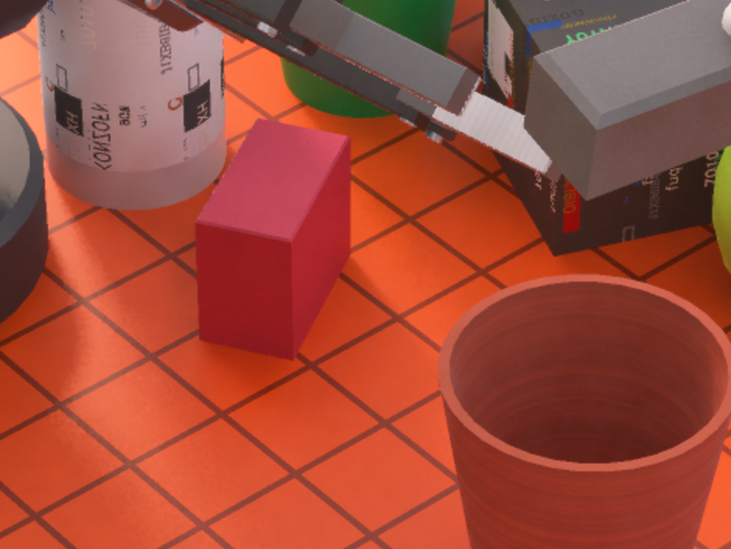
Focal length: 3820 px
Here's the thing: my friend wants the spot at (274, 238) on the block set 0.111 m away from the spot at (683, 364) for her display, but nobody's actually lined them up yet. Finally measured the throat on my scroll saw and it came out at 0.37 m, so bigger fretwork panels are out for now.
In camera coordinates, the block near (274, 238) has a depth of 1.082 m.
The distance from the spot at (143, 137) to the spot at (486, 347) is 0.177 m.
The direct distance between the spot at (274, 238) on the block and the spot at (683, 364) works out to 0.133 m.
